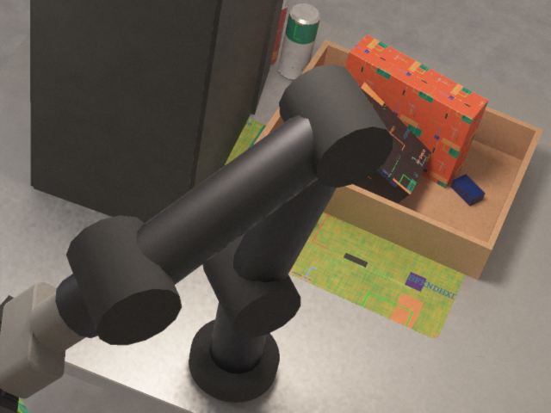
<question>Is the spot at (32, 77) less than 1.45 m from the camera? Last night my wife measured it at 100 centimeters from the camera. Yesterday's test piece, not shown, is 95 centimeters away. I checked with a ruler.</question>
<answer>Yes.</answer>
